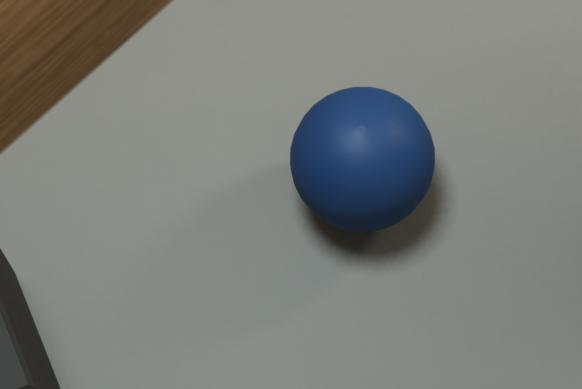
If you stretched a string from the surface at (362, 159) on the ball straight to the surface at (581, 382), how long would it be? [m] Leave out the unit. 0.144
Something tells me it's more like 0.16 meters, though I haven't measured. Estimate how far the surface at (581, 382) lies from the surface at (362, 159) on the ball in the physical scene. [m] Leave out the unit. 0.144
